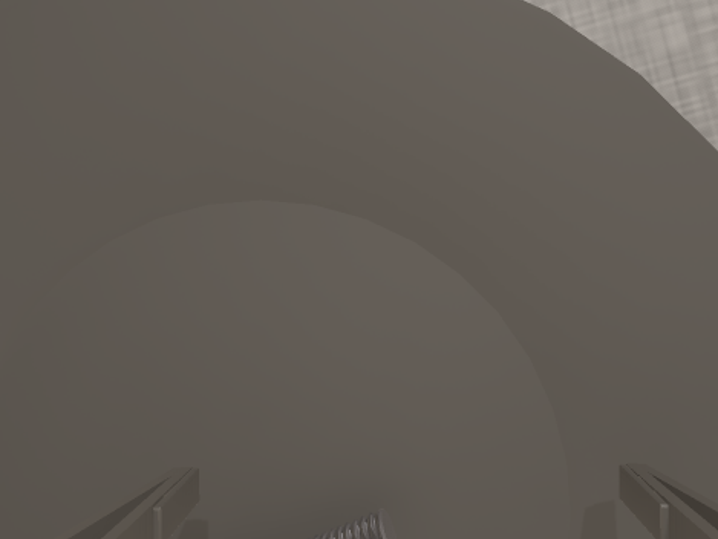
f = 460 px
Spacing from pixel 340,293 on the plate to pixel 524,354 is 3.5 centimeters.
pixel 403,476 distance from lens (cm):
8.4
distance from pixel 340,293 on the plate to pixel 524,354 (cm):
3.5
